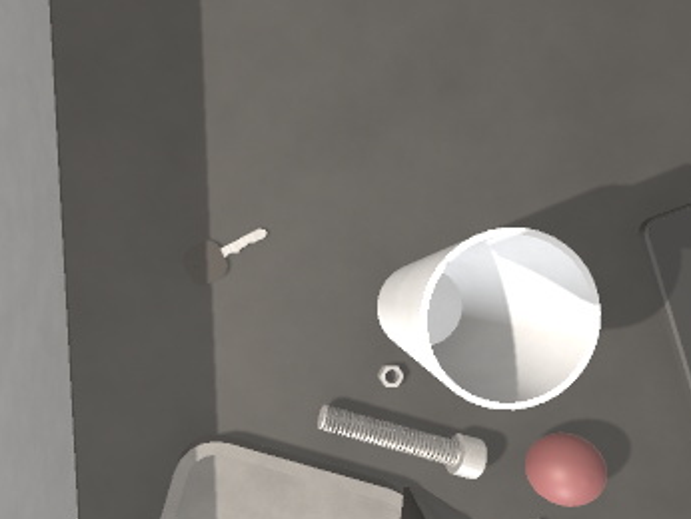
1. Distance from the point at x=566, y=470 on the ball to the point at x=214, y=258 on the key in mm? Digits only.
236
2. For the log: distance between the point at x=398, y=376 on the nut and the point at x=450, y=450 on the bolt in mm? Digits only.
53
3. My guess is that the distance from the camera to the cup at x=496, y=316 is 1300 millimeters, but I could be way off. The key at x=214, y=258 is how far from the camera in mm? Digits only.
340
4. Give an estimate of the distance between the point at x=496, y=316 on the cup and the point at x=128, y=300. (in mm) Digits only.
213
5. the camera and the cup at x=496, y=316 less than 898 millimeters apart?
Yes
